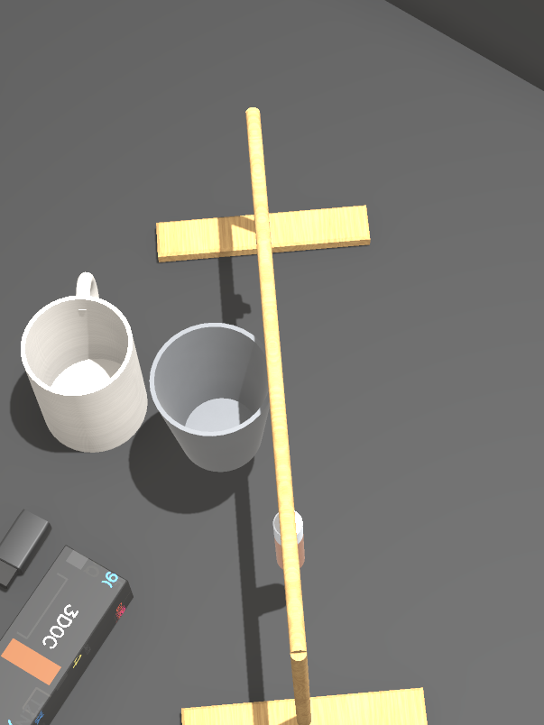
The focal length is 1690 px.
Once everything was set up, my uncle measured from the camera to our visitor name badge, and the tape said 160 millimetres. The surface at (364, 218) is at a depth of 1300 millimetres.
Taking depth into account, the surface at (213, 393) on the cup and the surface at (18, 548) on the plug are 175 millimetres apart.
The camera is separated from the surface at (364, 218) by 1300 millimetres.
